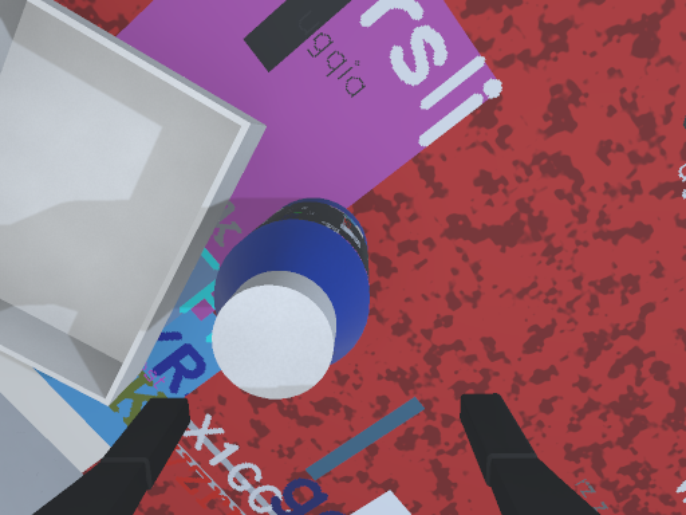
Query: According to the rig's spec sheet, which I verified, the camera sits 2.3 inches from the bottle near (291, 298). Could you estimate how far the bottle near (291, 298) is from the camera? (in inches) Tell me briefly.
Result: Depth: 2.3 inches.
